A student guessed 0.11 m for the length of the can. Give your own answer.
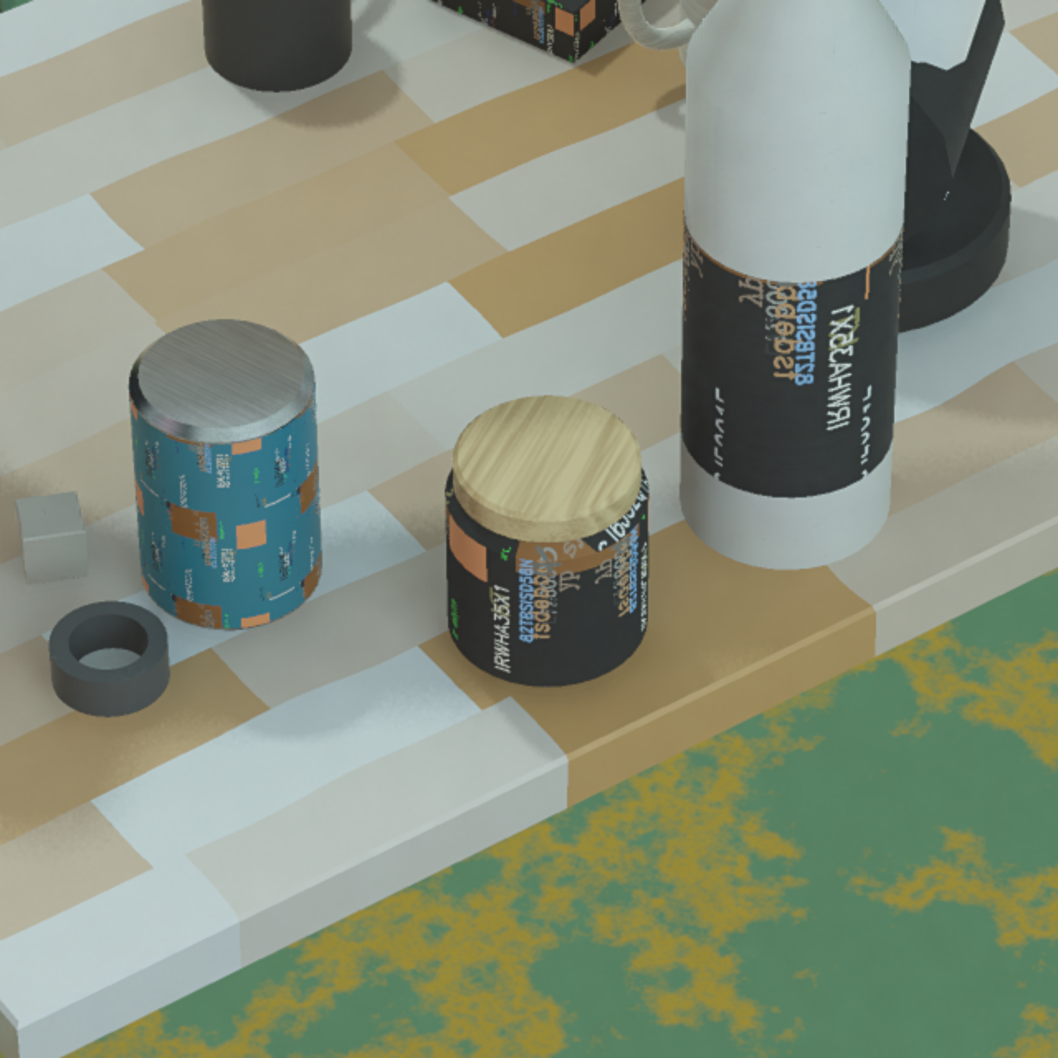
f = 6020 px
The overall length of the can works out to 0.13 m.
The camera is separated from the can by 2.38 m.
